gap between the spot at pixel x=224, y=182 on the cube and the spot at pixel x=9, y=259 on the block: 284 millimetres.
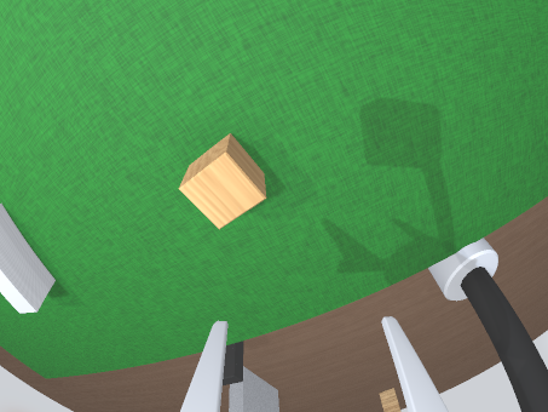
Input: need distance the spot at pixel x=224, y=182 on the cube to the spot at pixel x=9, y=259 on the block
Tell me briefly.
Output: 284 millimetres
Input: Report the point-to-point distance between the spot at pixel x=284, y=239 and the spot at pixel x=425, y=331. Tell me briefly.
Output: 2173 millimetres
